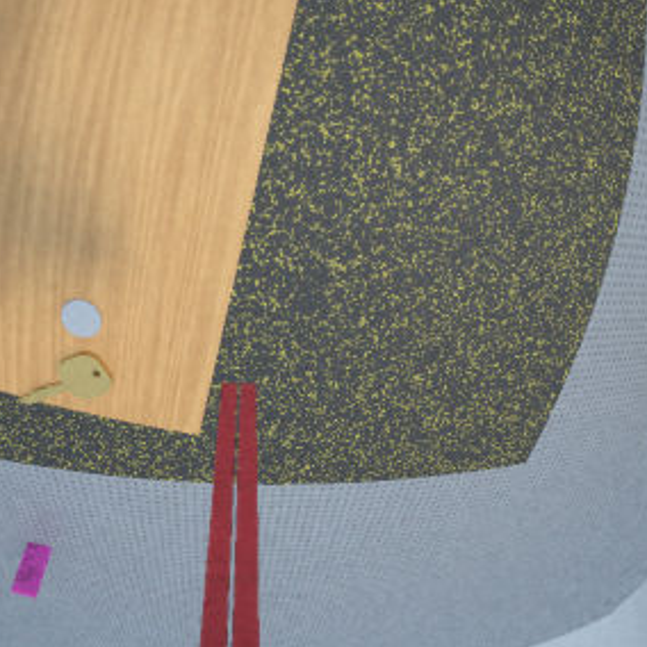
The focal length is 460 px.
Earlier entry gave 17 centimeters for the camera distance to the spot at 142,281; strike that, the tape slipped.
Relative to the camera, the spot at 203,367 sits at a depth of 19.2 centimeters.
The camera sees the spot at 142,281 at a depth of 16.8 centimeters.
